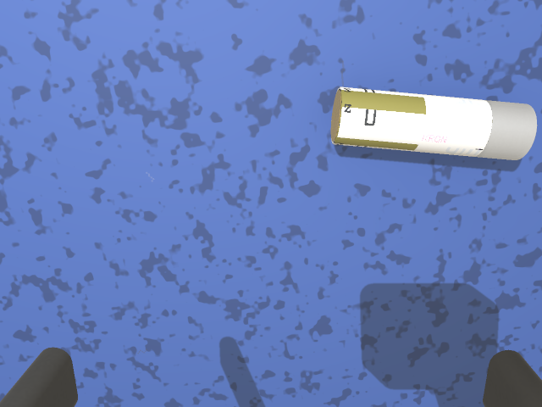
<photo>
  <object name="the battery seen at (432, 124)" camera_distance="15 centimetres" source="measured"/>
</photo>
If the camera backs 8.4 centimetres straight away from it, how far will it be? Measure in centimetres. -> 23.4
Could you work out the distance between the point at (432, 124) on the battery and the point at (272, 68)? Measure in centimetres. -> 6.2
